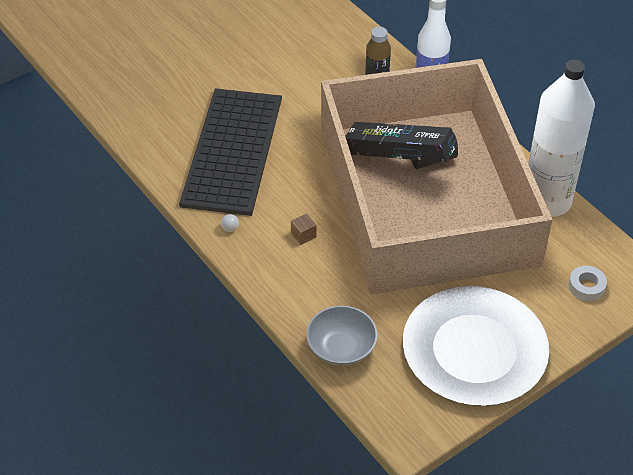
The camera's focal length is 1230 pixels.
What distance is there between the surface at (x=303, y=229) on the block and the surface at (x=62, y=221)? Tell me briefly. Straight line: 1.12 meters.
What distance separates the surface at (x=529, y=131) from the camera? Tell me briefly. About 3.24 meters.
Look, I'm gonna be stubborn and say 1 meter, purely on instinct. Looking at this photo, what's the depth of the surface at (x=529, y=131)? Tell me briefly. The camera is 3.24 meters from the surface at (x=529, y=131).
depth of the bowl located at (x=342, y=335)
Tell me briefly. Maybe 1.99 meters.
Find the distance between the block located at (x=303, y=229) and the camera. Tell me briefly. The depth is 2.1 meters.
